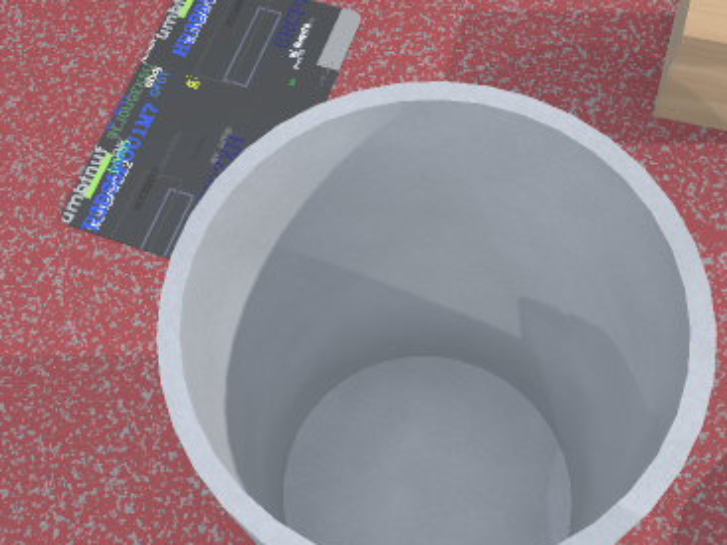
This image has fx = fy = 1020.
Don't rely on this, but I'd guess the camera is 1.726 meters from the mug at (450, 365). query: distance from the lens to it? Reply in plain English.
The distance from the camera to the mug at (450, 365) is 0.237 meters.
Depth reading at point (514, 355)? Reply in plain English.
In camera coordinates, point (514, 355) has a depth of 0.218 meters.
